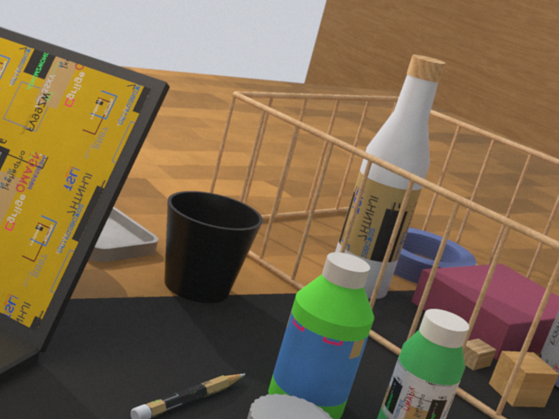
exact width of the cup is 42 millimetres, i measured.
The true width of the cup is 42 millimetres.
